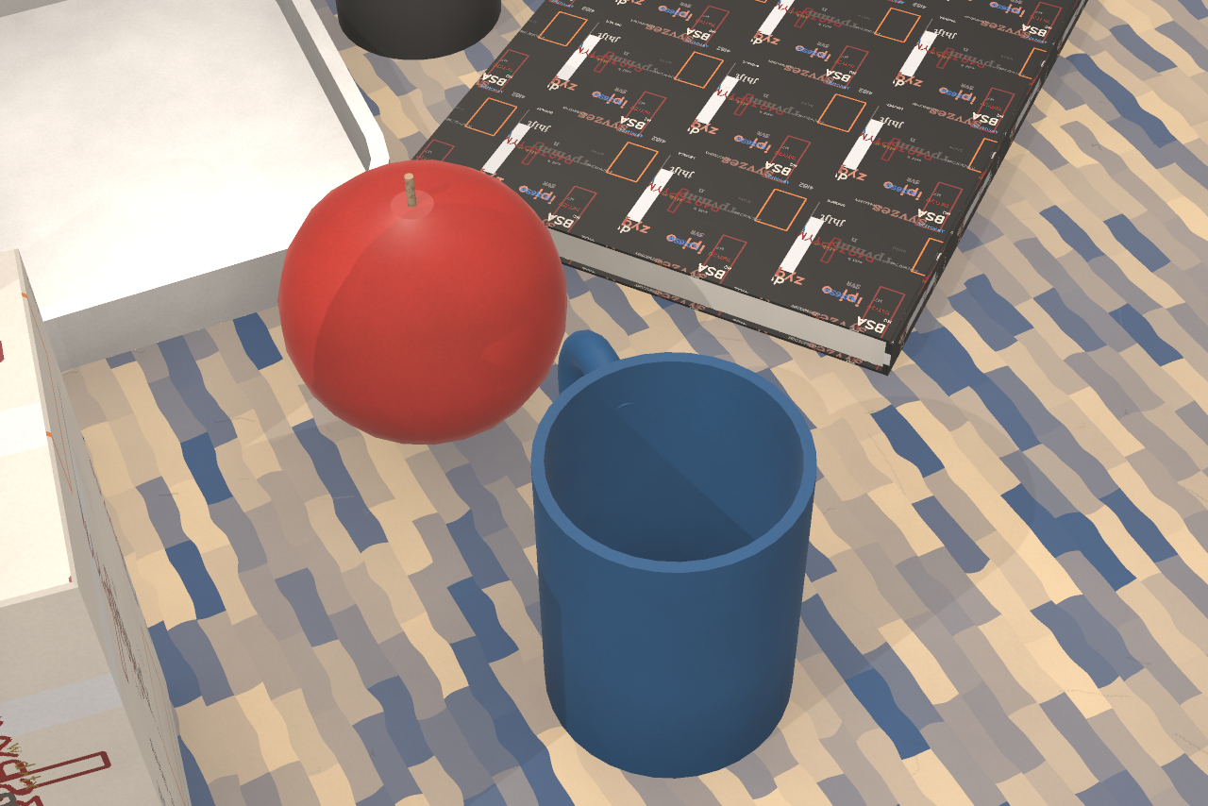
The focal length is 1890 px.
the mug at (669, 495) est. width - 6.3 cm
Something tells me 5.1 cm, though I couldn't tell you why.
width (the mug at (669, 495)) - 6.3 cm
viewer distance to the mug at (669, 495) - 49.3 cm
